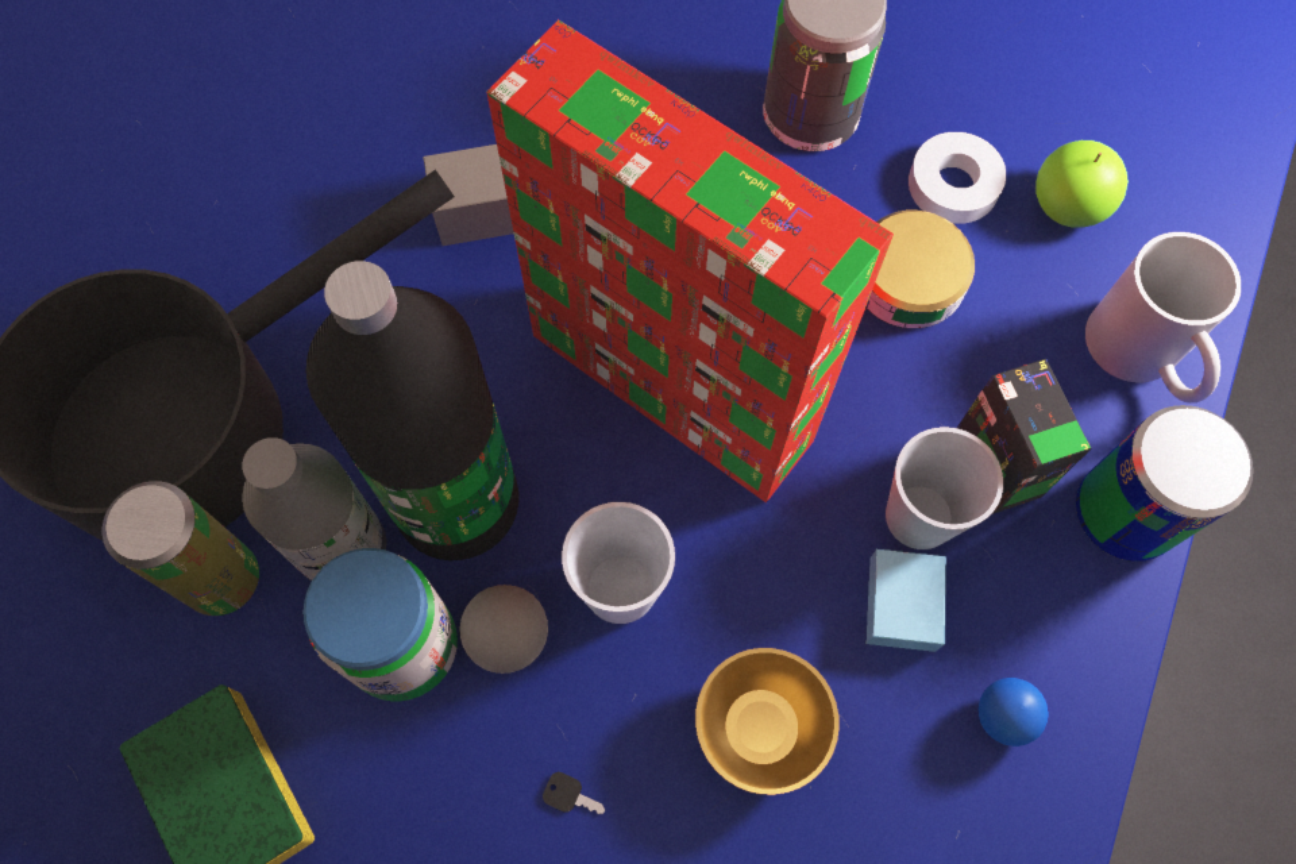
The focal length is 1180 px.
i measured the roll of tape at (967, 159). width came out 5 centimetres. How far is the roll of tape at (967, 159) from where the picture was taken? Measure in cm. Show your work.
Real span: about 5.0 cm (given)
Edge pixels: (916, 158), (999, 194)
Span in the image = sqrt((999 - 916)^2 + (194 - 158)^2) = 90 px
Distance = focal length * real span / span in the image = 1180 * 5.0 / 90 = 65.6 cm
